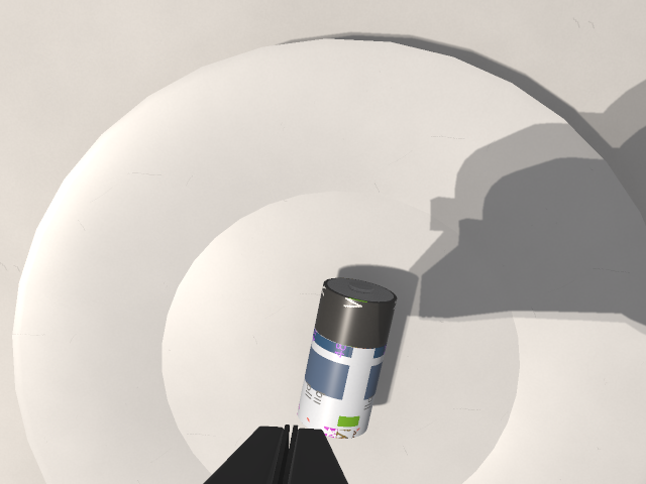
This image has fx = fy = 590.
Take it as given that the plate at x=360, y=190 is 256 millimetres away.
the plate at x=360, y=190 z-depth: 256 millimetres
